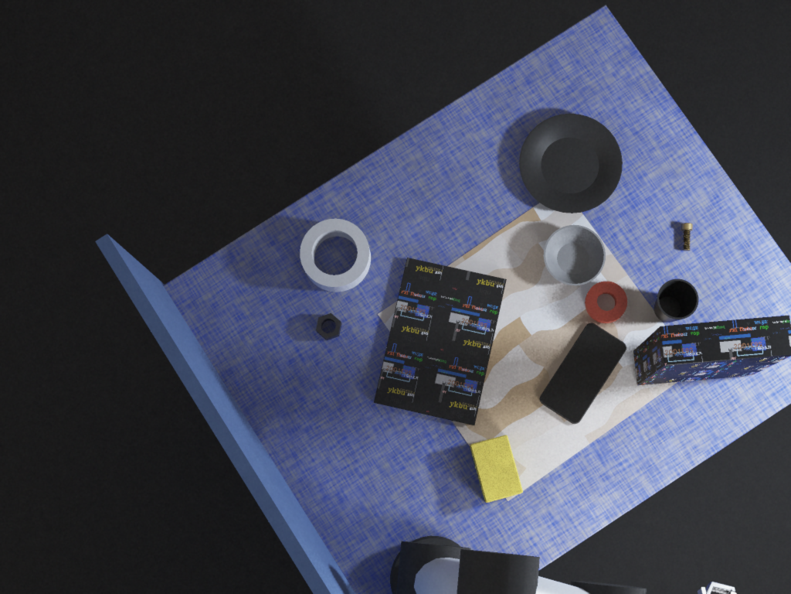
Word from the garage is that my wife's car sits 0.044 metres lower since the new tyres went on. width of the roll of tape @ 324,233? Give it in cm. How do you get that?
Distance from the camera ≈ 225.4 cm
Edges: (304, 270), (366, 239)
Span in the image = √((366 − 304)² + (270 − 239)²) = 69 px
Focal length ≈ 1360 px
Physical span = distance from the camera × span in the image ÷ focal length = 225.4 × 69 ÷ 1360 = 11.4 cm
